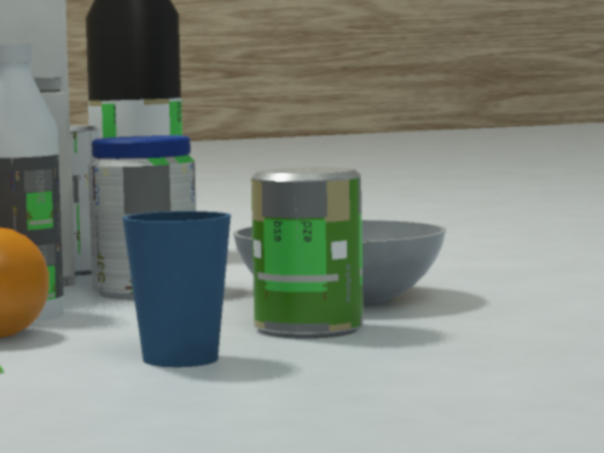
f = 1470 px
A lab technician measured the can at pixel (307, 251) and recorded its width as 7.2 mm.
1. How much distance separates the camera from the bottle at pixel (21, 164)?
107cm
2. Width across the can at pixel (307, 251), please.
7.2 mm can't be right. It looks like about 7.2cm.
